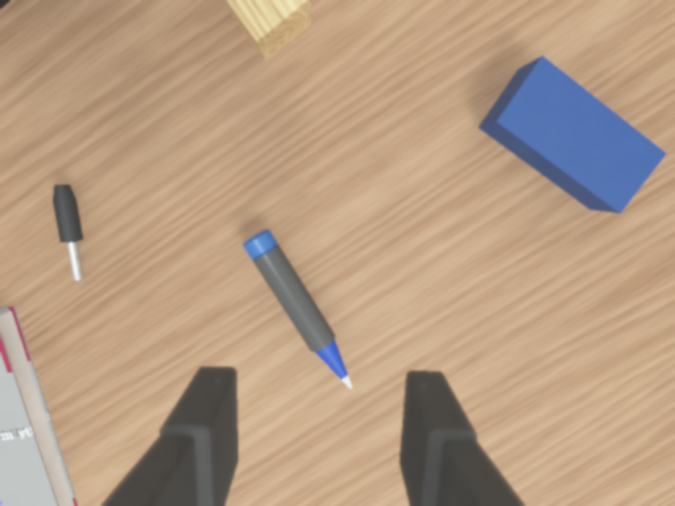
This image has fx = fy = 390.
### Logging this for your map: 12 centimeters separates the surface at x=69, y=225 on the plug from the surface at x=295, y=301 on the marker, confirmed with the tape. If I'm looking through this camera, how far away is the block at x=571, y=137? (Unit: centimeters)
18.6 centimetres

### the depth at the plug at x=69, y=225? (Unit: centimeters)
19.7 centimetres

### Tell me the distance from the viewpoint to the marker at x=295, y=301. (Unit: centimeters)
20.3 centimetres

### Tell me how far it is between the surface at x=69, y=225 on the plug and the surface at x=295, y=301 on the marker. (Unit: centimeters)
12 centimetres

